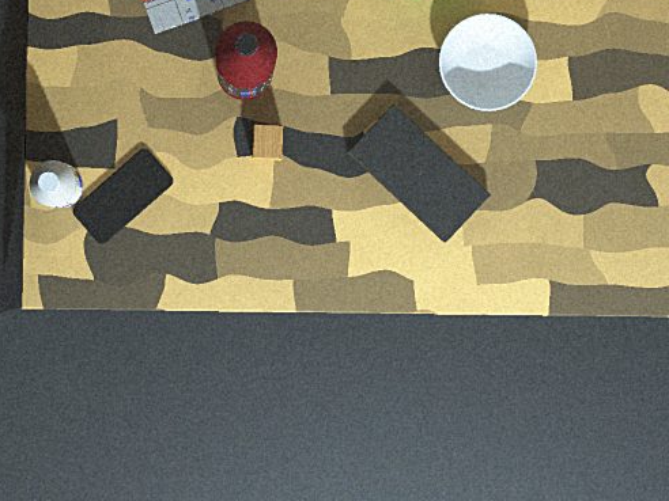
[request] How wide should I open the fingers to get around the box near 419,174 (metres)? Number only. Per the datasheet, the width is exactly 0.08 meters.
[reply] 0.08
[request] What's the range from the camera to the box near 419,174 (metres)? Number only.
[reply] 1.61
